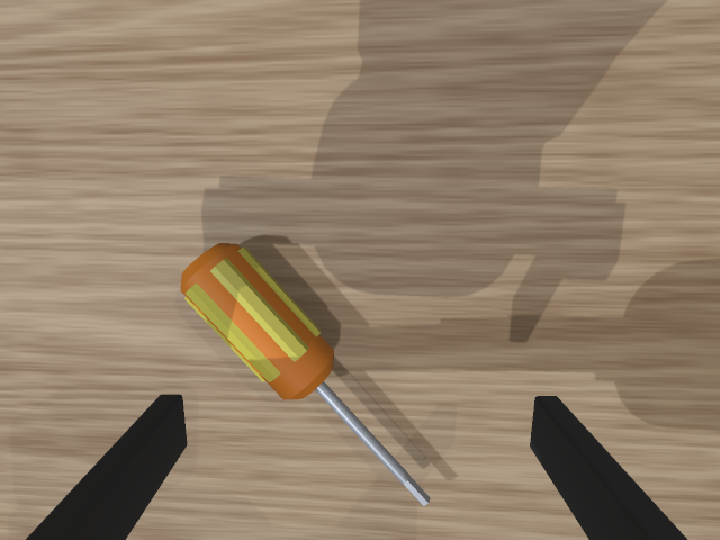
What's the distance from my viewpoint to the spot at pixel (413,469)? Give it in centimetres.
Roughly 13.4 centimeters.

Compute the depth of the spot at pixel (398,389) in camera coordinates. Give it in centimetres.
Roughly 12.8 centimeters from the viewpoint.

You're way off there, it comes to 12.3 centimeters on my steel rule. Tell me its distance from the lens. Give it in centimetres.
The stated value is 12.3 centimeters.

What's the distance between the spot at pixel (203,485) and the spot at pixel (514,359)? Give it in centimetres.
Straight line: 10.7 centimeters.

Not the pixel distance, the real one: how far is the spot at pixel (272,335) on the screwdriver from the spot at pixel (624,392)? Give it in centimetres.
Straight line: 10.2 centimeters.

